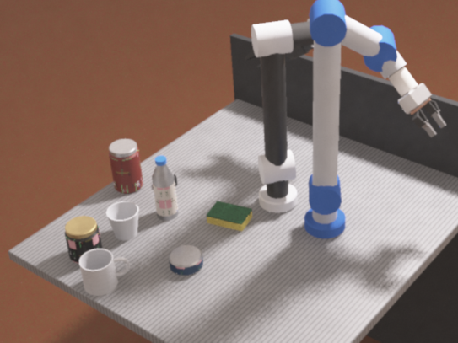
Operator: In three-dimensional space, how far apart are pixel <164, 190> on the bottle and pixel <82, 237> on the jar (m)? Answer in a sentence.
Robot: A string stretched from pixel <164, 190> on the bottle to pixel <82, 237> on the jar would measure 0.26 metres.
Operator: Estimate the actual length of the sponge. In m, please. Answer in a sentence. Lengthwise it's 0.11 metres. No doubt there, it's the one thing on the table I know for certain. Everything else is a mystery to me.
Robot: The longest visible dimension of the sponge is 0.11 metres.
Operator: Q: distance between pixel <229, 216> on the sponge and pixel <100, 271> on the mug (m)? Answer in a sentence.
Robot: The vector from pixel <229, 216> on the sponge to pixel <100, 271> on the mug has a length of 0.39 metres.
